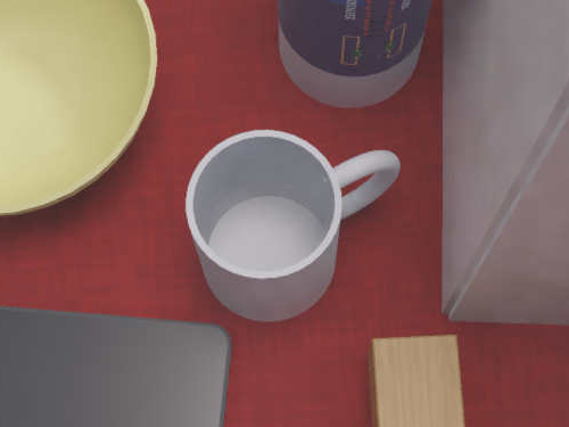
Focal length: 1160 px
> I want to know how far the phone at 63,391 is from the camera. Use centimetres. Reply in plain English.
The depth at the phone at 63,391 is 56.1 centimeters.
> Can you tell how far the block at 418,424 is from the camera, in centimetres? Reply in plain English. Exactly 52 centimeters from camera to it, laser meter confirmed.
The z-distance from the camera to the block at 418,424 is 52 centimeters.
